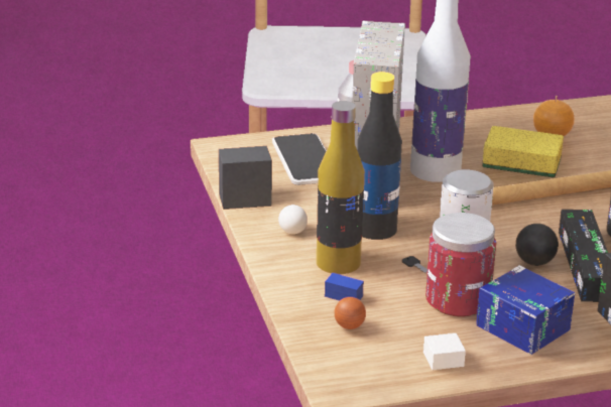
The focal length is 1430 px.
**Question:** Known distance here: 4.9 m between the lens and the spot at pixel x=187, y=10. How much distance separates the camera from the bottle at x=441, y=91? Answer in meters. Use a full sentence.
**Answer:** The range from the camera to the bottle at x=441, y=91 is 2.1 m.

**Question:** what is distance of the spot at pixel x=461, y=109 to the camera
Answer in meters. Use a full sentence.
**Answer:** The distance from the camera to the spot at pixel x=461, y=109 is 2.1 m.

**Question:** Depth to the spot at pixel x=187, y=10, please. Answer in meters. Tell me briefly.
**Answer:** The depth at the spot at pixel x=187, y=10 is 4.9 m.

